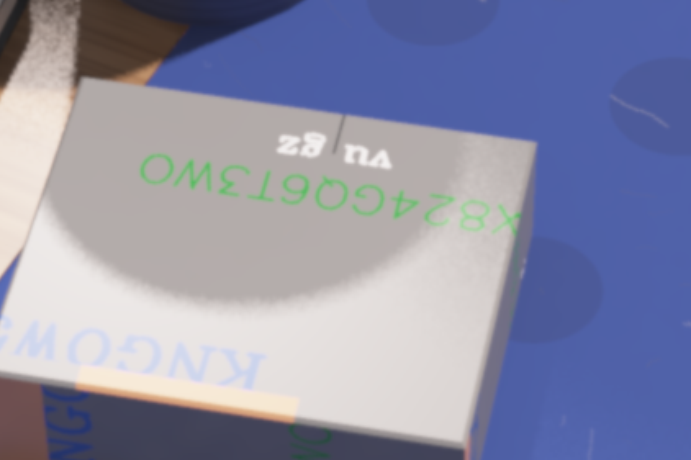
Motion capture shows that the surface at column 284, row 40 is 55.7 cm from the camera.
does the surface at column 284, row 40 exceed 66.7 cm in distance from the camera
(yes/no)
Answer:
No.
